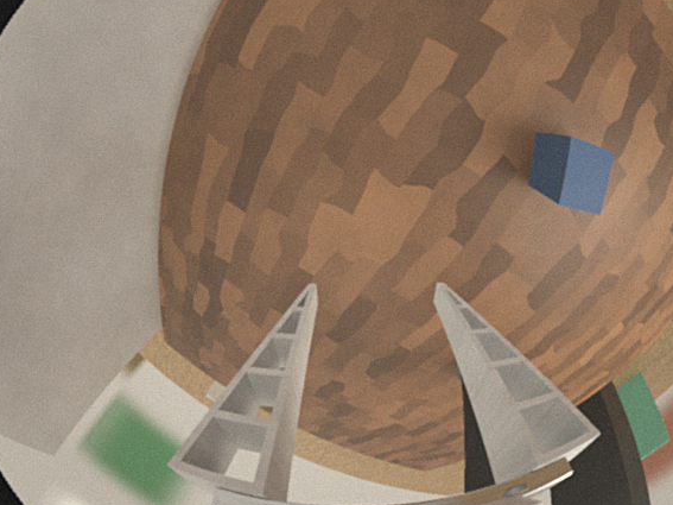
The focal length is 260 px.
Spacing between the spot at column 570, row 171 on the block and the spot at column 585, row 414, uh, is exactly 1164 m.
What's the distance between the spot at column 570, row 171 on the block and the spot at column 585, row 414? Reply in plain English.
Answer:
About 1164 mm, going by the photo. Is 1164 m a typo?
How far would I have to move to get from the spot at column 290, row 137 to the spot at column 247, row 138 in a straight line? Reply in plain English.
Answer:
Roughly 61 mm.
